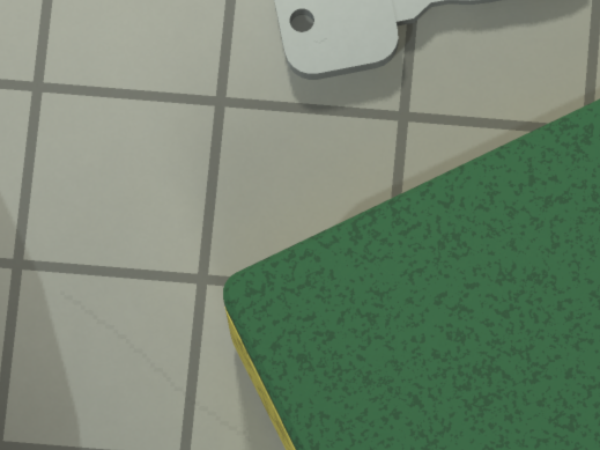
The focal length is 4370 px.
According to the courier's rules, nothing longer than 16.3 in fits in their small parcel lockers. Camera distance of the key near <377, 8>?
Maybe 27.8 in.

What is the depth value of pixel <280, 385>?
It's about 26.1 in away.

